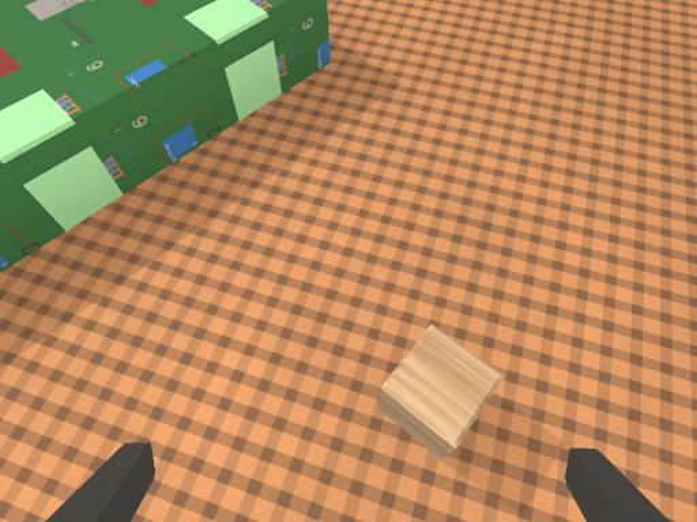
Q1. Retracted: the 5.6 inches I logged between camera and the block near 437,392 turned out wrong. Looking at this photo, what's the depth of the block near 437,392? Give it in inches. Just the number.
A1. 4.2

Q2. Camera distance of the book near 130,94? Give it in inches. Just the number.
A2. 5.6

